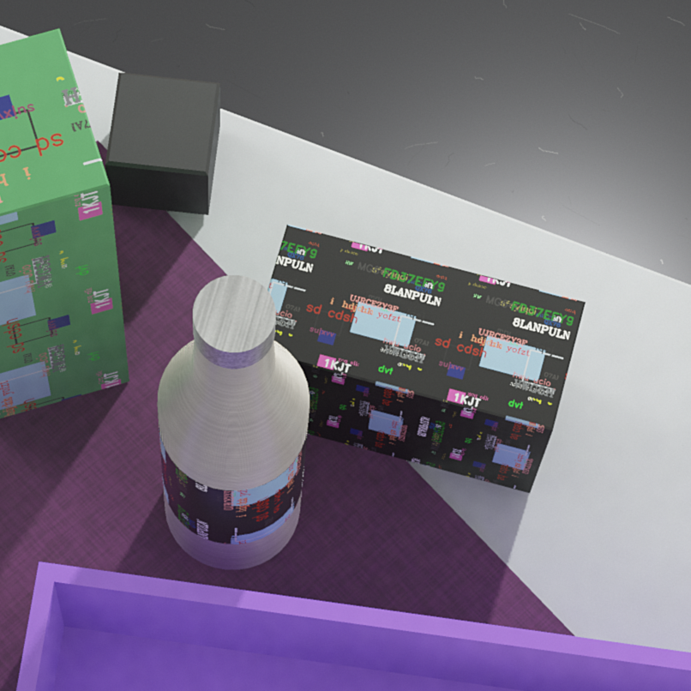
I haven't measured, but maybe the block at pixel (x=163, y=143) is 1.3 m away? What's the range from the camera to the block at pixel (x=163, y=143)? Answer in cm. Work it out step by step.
Real size ~ 4.8 cm
Edge pixels: (109, 137), (216, 149)
Apparent size = sqrt((216 - 109)**2 + (149 - 137)**2) = 108 px
Focal length ~ 2610 px
Distance = focal length * real size / apparent size = 2610 * 4.8 / 108 = 116.0 cm
